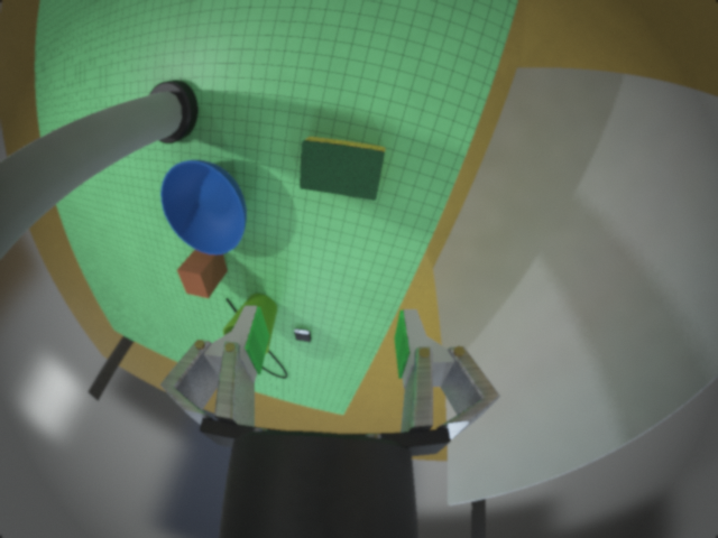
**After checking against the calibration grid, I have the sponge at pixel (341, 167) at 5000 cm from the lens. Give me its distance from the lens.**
5000 cm can't be right. It looks like about 29 cm.

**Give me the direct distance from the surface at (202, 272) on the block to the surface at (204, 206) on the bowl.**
Just about 9.9 cm.

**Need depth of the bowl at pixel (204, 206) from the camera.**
The bowl at pixel (204, 206) sits about 36.6 cm away.

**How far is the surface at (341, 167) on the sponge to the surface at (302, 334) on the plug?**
I get 33.6 cm.

